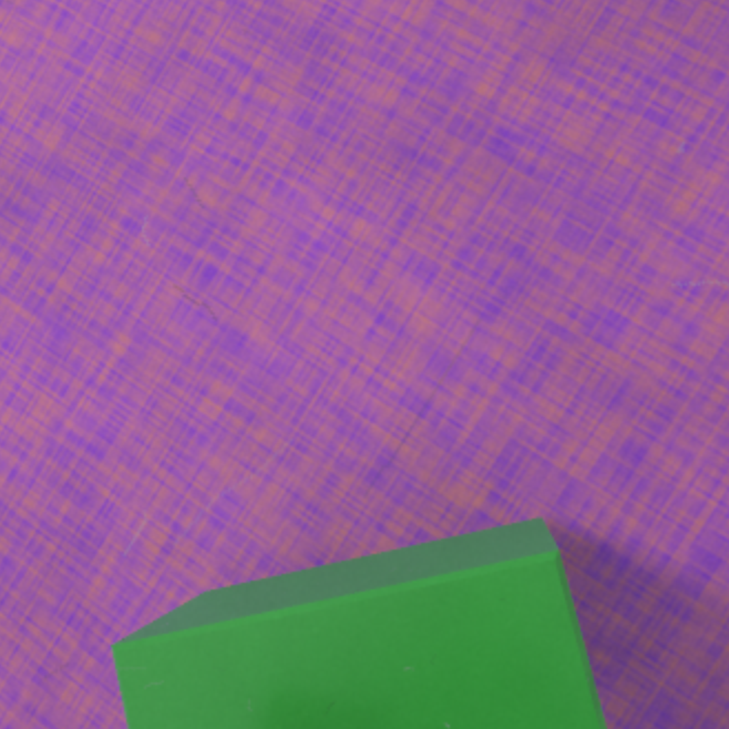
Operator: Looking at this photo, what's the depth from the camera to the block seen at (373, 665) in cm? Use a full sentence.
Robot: The camera sees the block seen at (373, 665) at a depth of 12.3 centimeters.
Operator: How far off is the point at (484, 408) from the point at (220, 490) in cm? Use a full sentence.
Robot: From the point at (220, 490) to the point at (484, 408) it is 5.6 centimeters.
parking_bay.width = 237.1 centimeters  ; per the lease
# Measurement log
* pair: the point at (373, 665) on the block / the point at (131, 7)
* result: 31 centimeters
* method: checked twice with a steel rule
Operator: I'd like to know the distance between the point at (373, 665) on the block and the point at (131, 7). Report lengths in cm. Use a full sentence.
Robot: As the crow flies, the point at (373, 665) on the block to the point at (131, 7) is 31 centimeters.
